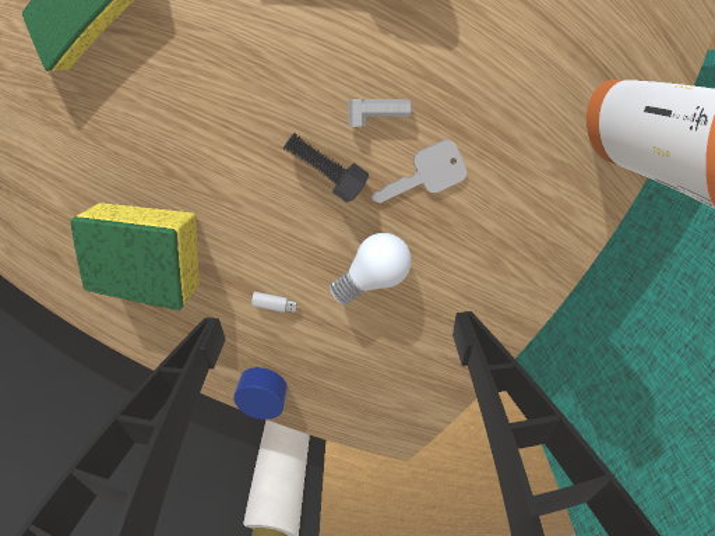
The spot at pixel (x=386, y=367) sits 0.273 meters from the camera.
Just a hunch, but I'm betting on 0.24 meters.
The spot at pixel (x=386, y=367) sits 0.273 meters from the camera.
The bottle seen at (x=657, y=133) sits 0.121 meters from the camera.
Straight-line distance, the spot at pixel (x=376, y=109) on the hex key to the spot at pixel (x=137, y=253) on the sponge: 0.165 meters.
